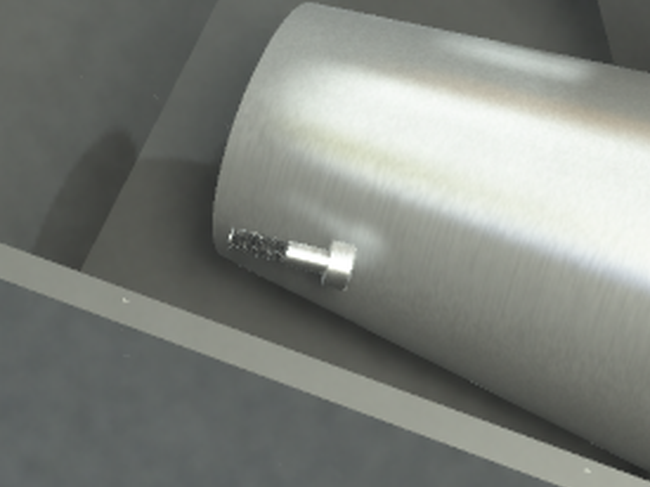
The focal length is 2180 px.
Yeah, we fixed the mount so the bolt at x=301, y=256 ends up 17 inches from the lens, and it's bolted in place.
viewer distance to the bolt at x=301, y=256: 17 inches
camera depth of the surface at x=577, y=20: 20.7 inches
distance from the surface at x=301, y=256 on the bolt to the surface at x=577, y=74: 2.6 inches
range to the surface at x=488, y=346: 17.1 inches
